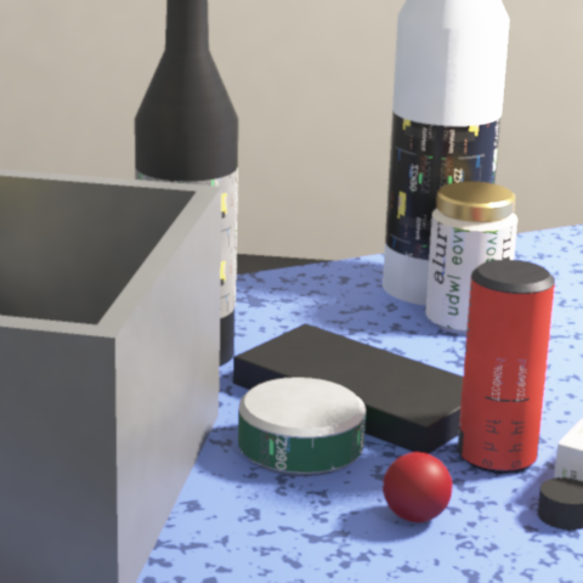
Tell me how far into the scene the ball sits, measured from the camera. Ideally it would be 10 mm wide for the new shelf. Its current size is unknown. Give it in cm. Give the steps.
Physical size ≈ 4.2 cm
Edge pixels: (383, 487), (452, 487)
Apparent size = 452 - 383 = 69 px
Focal length ≈ 1560 px
Distance = focal length * physical size / apparent size = 1560 * 4.2 / 69 = 95.0 cm
